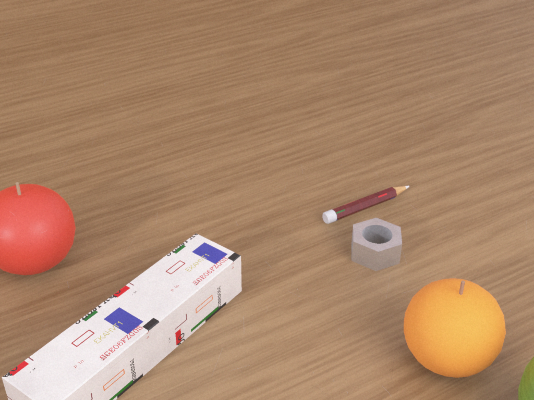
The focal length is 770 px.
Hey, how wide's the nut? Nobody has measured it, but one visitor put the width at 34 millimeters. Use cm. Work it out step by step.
Depth ≈ 61.2 cm
Opposite edges: (351, 244), (401, 244)
Size in the image = 401 - 351 = 50 px
Real size = depth · size in the image / focal length = 61.2 · 50 / 770 = 4.0 cm
